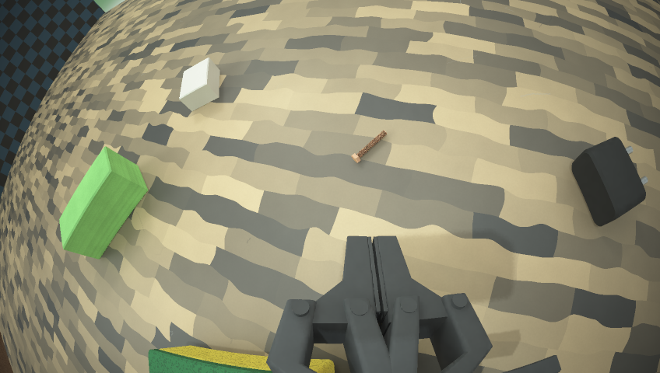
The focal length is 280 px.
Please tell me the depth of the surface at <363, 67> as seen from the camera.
About 16.8 centimeters
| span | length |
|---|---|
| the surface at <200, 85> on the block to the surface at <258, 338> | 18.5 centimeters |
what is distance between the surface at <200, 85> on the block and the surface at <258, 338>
18.5 centimeters
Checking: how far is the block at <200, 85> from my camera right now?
About 19.7 centimeters
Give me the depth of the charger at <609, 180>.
About 9.1 centimeters
